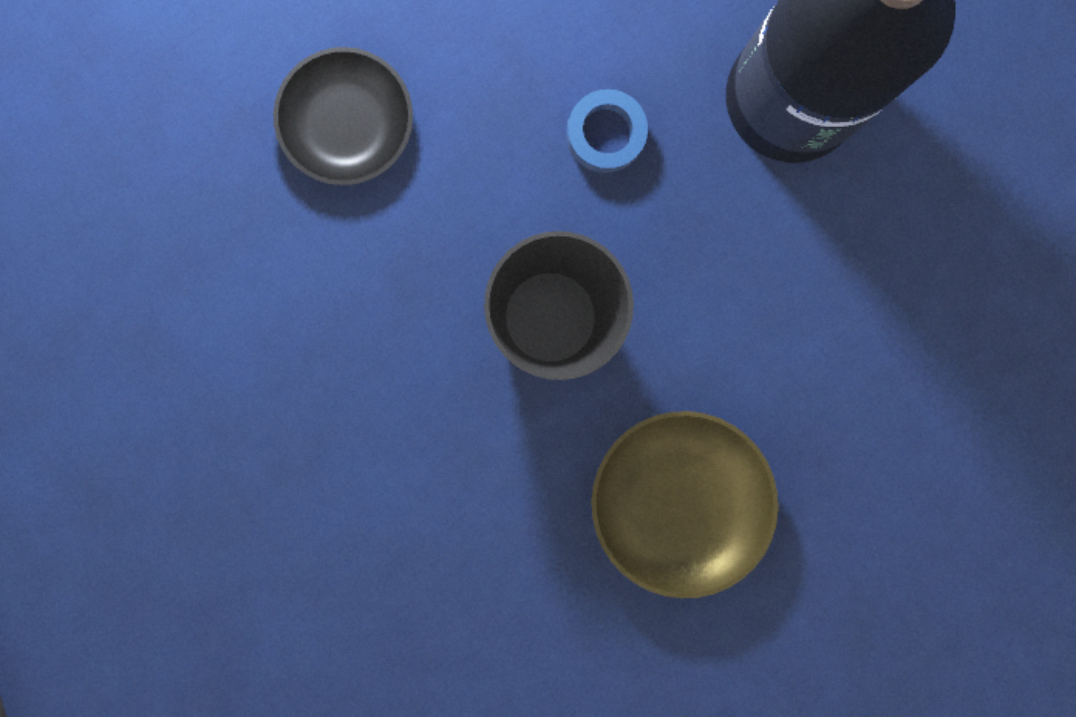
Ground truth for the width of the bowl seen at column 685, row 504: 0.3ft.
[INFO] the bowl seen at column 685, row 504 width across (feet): 0.3
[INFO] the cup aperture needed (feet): 0.2
